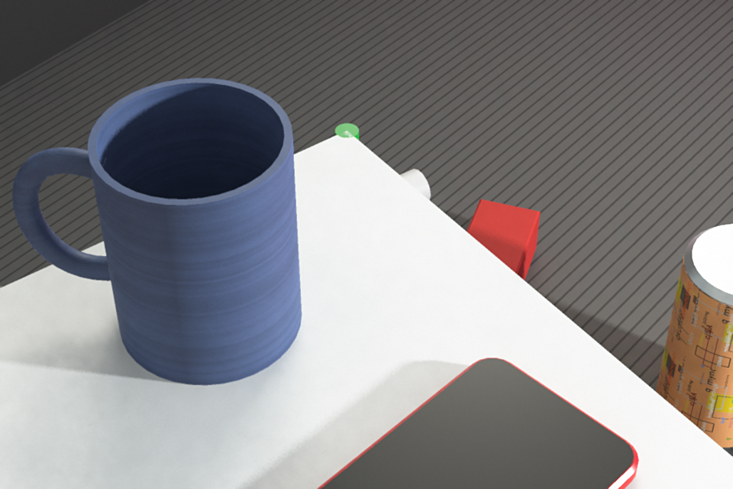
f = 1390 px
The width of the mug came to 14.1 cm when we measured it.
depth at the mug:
63.7 cm
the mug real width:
14.1 cm
